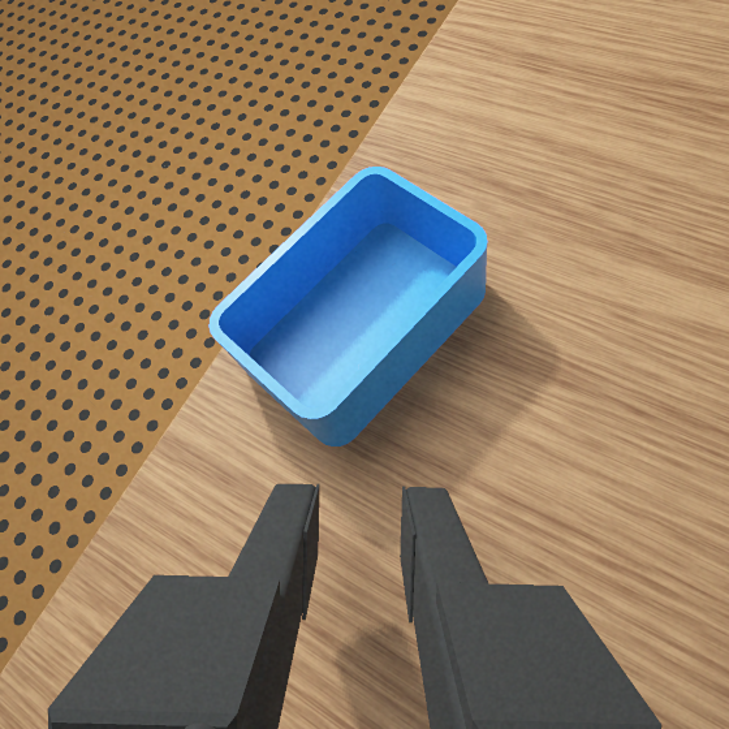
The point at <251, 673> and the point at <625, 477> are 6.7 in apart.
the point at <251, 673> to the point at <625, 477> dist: 6.7 in
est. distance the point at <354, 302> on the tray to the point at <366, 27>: 54.8 in
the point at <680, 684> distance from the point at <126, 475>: 39.6 in
